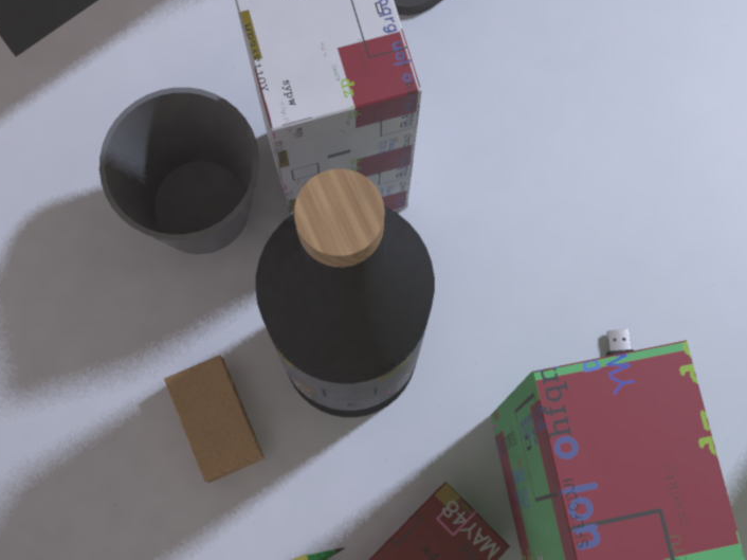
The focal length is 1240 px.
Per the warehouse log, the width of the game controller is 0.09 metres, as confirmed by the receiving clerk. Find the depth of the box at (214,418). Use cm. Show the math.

Real size ≈ 3.4 cm
Edges: (184, 430), (243, 406)
Size in the image = √((243 − 184)² + (430 − 406)²) = 64 px
Depth = focal length × real size / size in the image = 1240 × 3.4 / 64 = 65.9 cm
